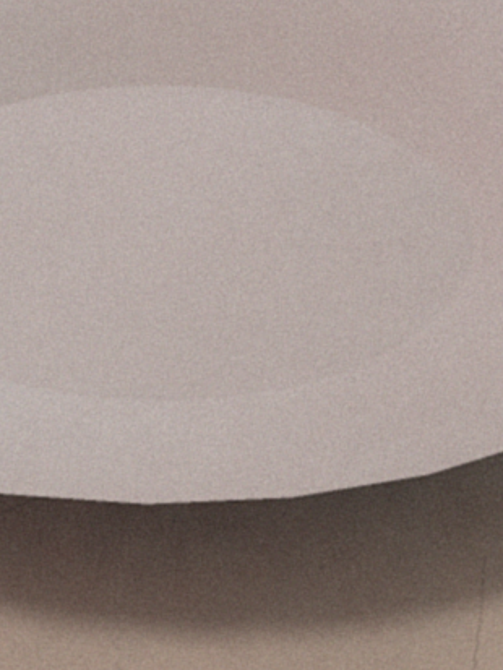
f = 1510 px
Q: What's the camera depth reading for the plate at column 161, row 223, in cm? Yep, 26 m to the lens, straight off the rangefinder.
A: I think there's been a mix-up: it looks like 26 cm, not 26 m.
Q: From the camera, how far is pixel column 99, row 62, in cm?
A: Approximately 31 cm.
